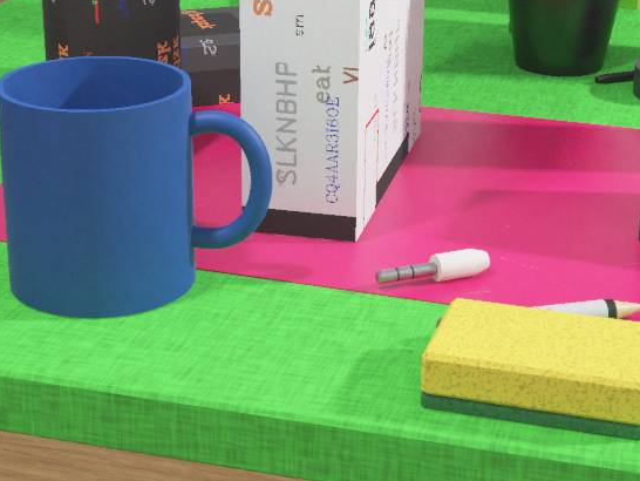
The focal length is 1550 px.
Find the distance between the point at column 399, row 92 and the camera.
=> It's roughly 84 centimetres from the lens.
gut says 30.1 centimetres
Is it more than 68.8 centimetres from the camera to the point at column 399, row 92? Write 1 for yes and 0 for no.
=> 1
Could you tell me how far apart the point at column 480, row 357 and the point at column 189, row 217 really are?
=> Somewhere around 16.7 centimetres.
